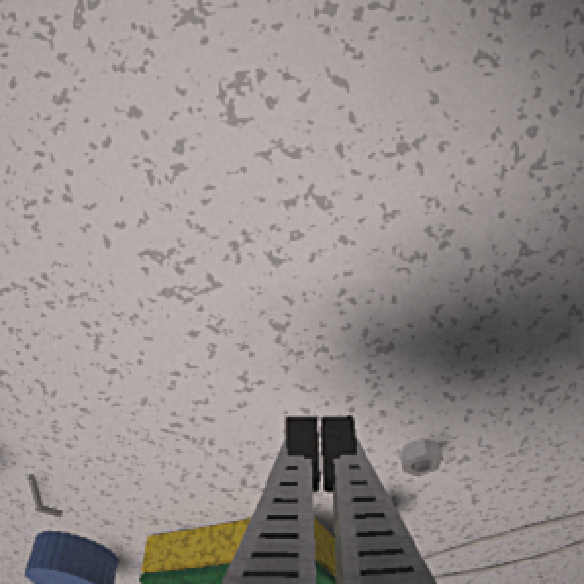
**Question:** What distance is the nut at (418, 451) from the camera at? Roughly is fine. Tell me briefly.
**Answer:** Close to 8 inches.

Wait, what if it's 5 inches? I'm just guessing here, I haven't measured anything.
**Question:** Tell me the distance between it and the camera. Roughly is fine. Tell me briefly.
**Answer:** Somewhere near 8 inches.

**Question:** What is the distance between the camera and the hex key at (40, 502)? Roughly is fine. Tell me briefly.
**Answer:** Somewhere near 10 inches.

